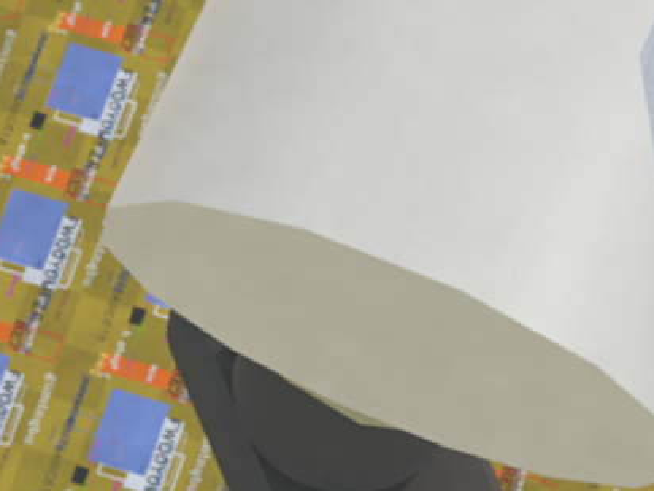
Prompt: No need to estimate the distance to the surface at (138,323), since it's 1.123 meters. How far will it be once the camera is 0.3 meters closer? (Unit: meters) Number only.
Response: 0.823

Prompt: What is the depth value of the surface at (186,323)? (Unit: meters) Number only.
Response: 0.292

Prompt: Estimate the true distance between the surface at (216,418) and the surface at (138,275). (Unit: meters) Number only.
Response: 0.088

